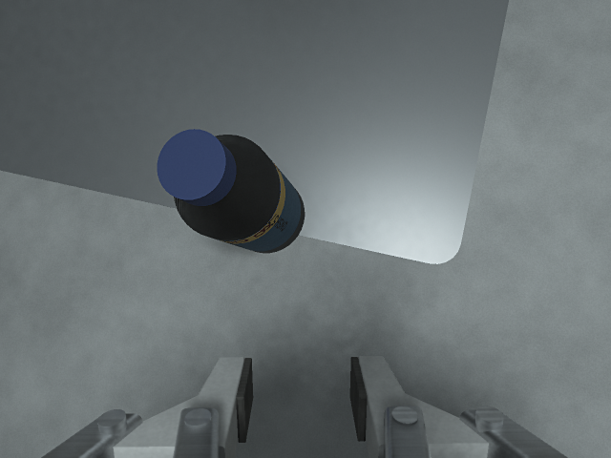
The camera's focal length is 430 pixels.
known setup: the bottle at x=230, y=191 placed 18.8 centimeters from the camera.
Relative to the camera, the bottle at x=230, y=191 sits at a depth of 18.8 centimeters.
